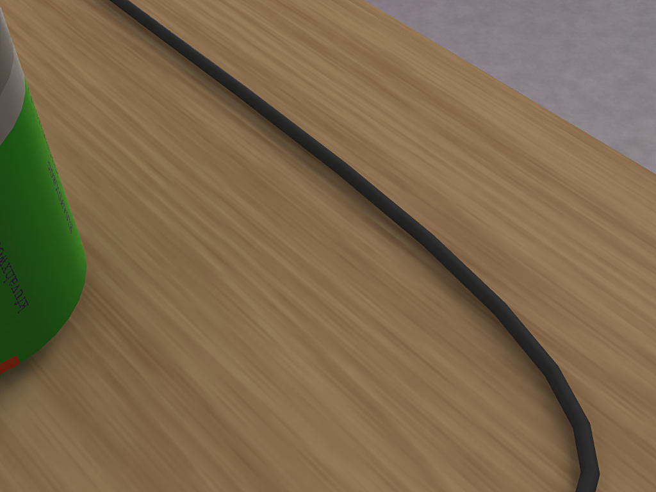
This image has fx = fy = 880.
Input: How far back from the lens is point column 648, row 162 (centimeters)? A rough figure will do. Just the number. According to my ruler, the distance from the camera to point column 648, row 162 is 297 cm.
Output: 297
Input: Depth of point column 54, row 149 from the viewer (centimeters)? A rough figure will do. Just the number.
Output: 31
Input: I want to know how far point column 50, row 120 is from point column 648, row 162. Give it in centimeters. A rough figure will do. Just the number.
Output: 291
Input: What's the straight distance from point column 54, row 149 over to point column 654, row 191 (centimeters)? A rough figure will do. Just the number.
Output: 21
